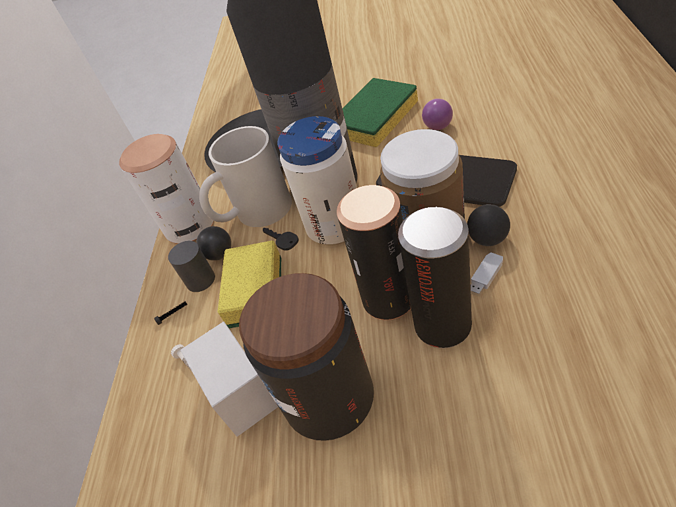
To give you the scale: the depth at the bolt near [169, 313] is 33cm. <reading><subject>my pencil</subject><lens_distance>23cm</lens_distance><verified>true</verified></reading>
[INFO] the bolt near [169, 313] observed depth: 33cm
